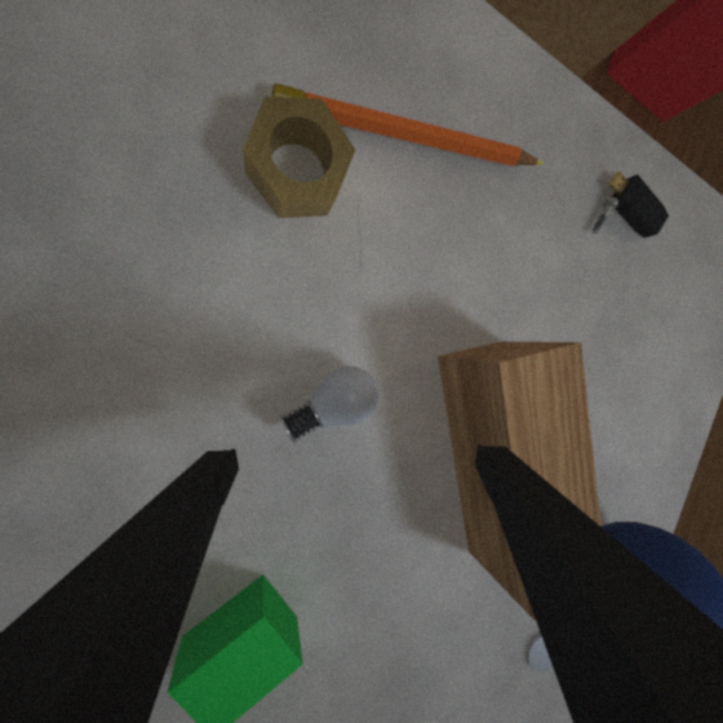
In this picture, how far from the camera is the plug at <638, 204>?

approximately 16.6 centimeters

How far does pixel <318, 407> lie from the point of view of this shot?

approximately 12.3 centimeters

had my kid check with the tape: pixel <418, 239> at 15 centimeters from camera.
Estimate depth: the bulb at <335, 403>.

approximately 12.4 centimeters

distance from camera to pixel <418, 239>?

15 centimeters

